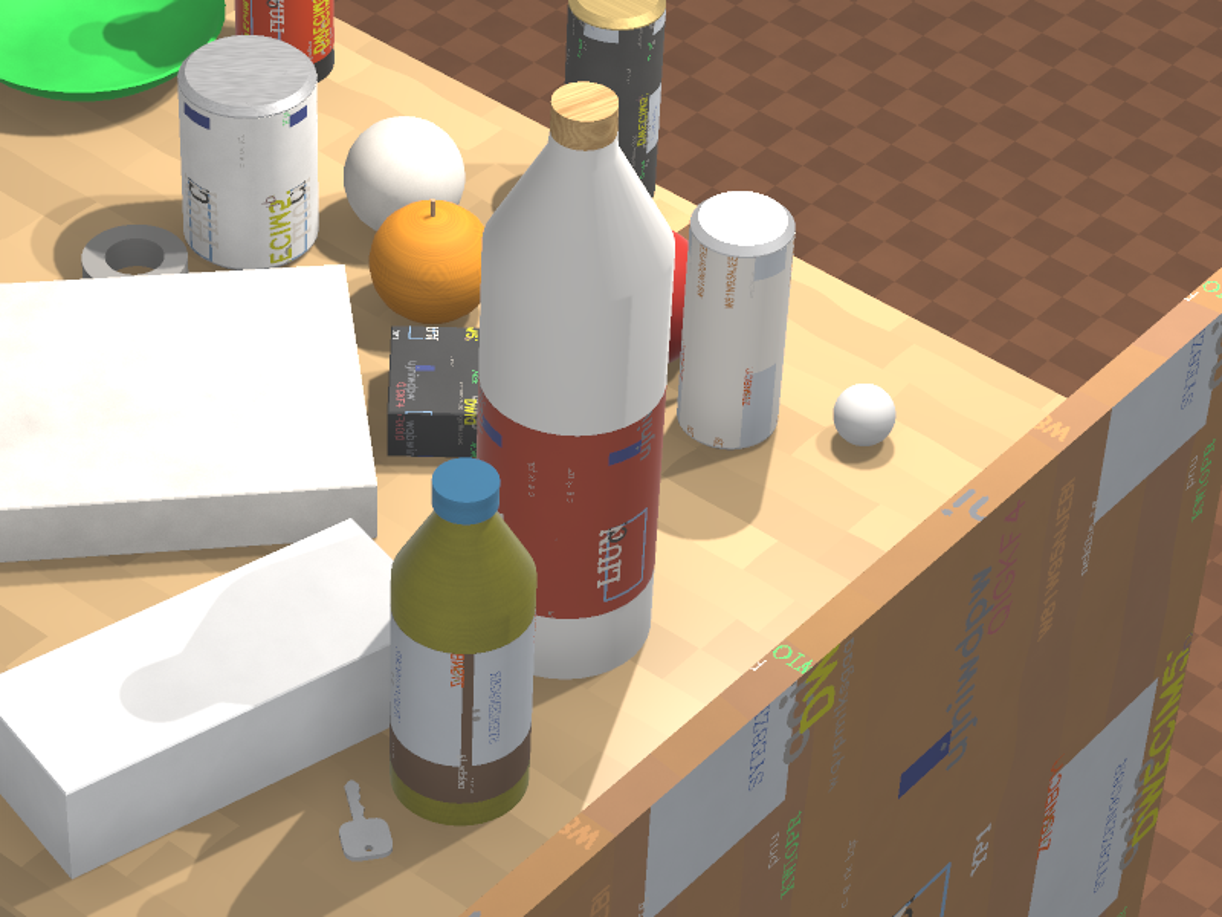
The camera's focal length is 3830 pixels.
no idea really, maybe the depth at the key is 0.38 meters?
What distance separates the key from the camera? 1.77 meters
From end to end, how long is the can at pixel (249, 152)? 0.13 meters
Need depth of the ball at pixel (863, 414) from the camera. 1.97 meters
